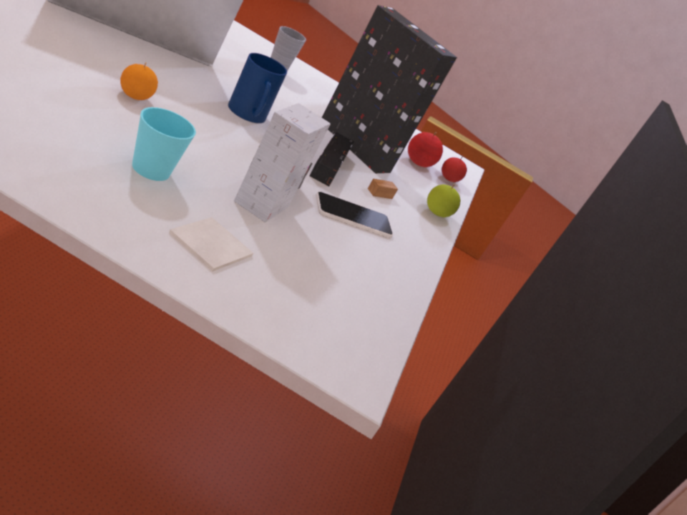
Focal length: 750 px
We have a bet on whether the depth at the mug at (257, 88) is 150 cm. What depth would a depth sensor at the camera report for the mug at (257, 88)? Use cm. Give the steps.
Actual span ≈ 8.1 cm
Edges: (238, 80), (275, 96)
Apparent span = √((275 - 238)² + (96 - 80)²) = 40 px
Depth = focal length · actual span / apparent span = 750 · 8.1 / 40 = 151.9 cm
